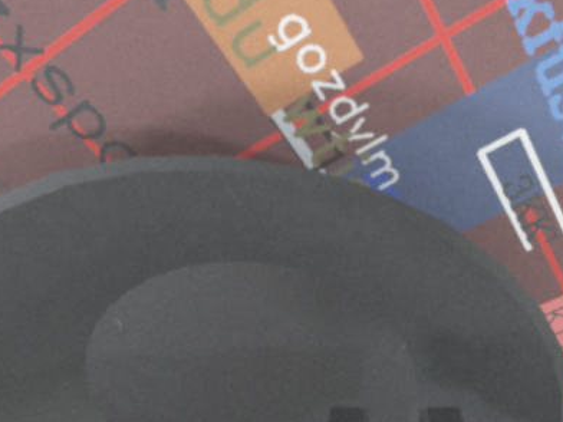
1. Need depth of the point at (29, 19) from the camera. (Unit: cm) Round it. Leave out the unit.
11
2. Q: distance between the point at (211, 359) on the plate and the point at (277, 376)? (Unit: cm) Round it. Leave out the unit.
2
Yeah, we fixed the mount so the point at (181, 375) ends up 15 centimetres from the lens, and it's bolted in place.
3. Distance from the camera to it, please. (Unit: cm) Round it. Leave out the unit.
15
